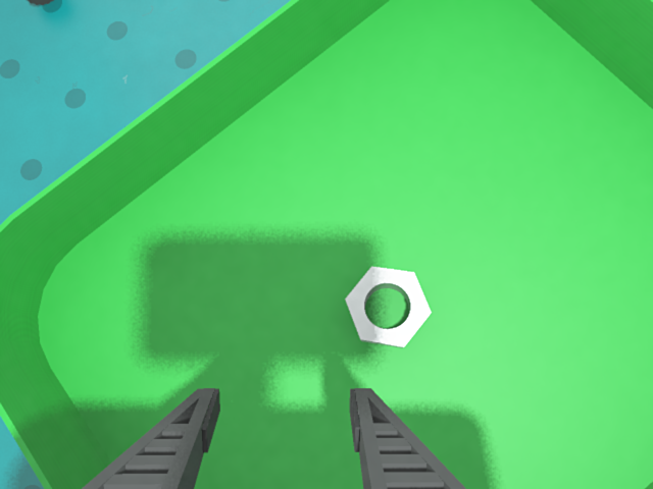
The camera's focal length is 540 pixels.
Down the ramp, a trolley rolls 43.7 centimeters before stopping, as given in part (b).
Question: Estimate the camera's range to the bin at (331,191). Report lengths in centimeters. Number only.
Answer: 26.5

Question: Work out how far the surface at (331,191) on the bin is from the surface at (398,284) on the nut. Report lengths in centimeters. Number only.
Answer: 6.1

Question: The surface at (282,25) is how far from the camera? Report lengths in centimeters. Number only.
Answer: 24.2

